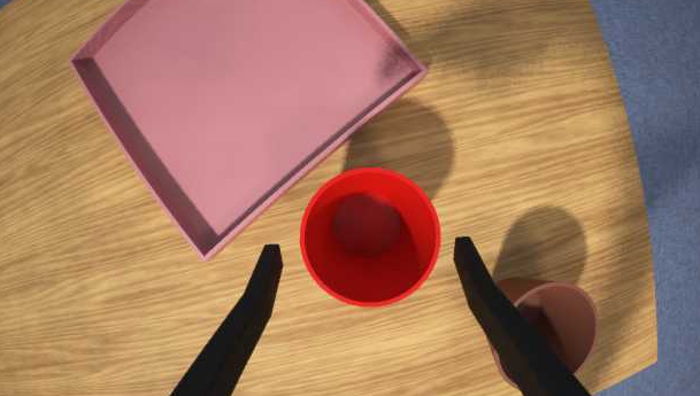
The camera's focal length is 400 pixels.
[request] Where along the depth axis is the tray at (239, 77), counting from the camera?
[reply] 32.4 cm.
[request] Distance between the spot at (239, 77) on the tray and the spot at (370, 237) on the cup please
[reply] 17.6 cm.
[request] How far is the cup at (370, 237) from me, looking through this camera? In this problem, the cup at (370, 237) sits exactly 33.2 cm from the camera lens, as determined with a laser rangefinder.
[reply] 33.2 cm.
